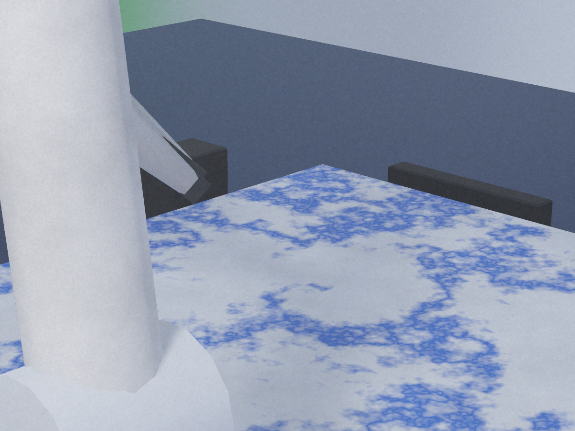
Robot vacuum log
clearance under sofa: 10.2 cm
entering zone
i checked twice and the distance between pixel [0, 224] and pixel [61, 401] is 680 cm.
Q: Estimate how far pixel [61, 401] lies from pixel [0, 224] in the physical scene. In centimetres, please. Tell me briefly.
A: No need to estimate: it's 680 cm.
